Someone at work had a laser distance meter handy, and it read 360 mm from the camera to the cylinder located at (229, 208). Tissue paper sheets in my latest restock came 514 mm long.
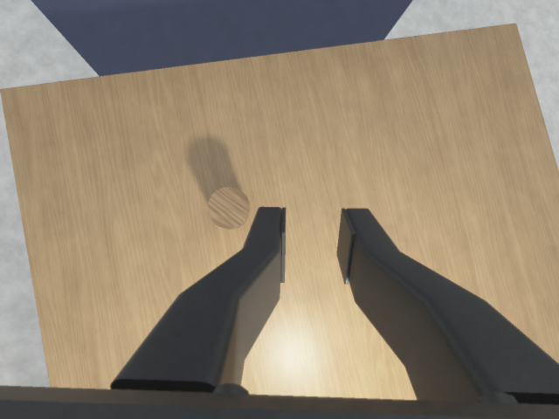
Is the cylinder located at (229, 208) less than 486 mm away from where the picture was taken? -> Yes.
